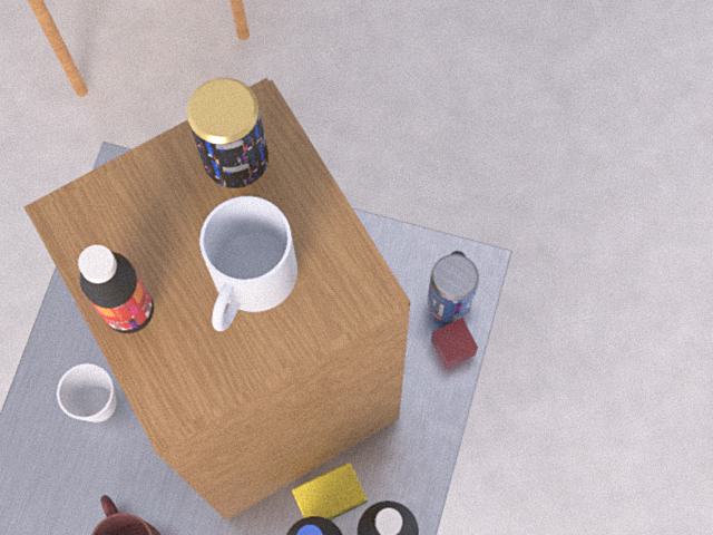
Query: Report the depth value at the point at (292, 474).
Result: about 1688 mm
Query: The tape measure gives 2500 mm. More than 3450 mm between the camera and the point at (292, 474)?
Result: no
